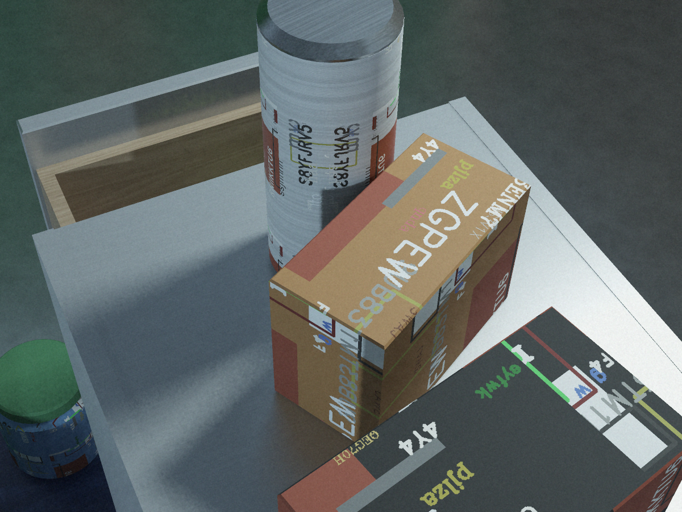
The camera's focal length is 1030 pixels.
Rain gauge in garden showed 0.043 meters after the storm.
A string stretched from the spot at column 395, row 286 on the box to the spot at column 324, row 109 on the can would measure 0.068 meters.
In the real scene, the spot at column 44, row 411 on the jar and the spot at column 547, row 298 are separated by 0.527 meters, point to point.
